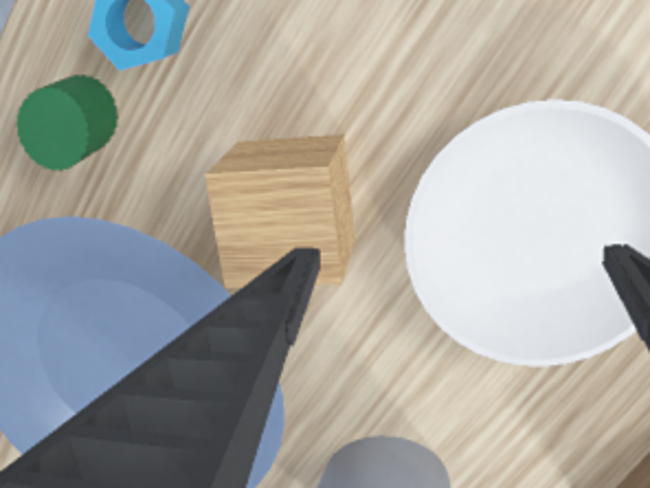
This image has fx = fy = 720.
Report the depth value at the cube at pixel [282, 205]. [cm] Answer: 23.9 cm.
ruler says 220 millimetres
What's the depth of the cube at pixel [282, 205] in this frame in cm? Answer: 22 cm.
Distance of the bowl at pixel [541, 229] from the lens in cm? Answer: 24.7 cm.
